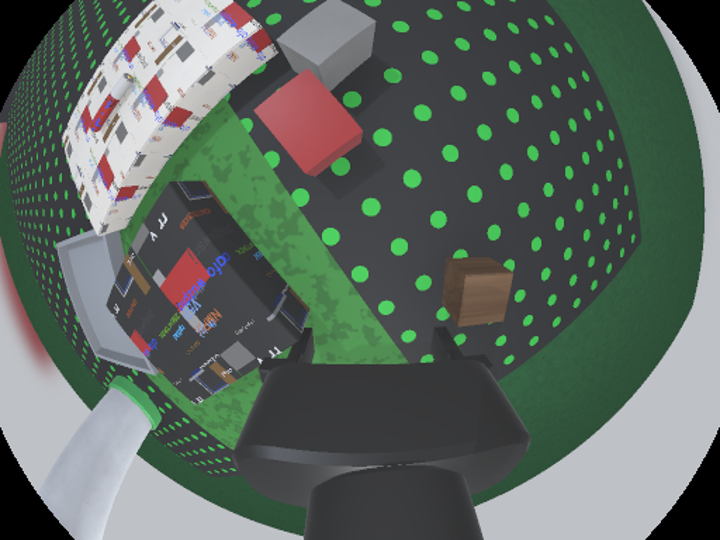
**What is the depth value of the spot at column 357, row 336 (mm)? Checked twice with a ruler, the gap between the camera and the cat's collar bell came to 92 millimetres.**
164 mm.

